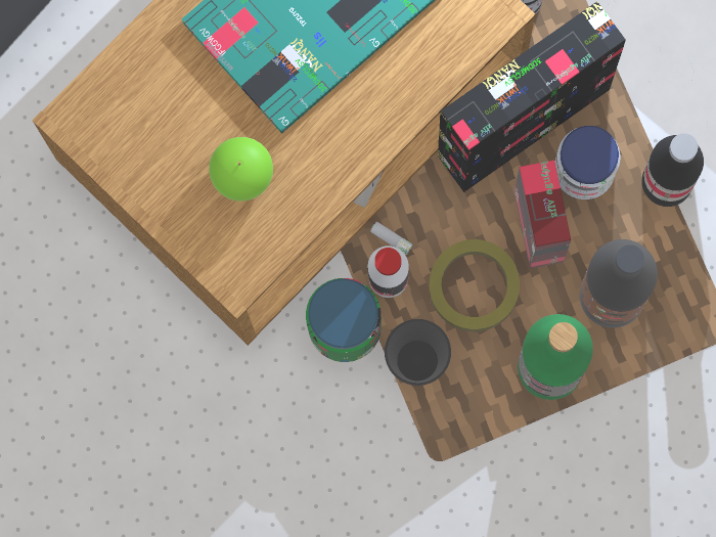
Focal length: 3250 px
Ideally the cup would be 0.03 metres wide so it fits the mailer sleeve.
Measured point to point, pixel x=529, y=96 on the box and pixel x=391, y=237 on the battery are 0.33 metres apart.
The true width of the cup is 0.07 metres.
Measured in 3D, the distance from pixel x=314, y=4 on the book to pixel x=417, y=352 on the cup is 0.45 metres.
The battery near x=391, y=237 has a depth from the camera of 3.76 metres.
